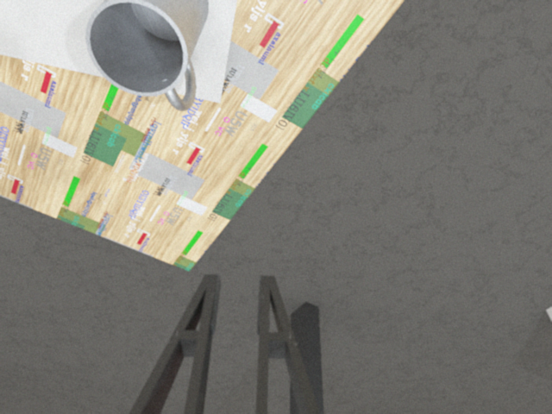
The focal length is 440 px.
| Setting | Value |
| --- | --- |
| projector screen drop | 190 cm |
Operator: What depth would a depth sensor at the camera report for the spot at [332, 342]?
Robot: 202.5 cm
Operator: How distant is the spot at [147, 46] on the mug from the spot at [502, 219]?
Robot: 140 cm
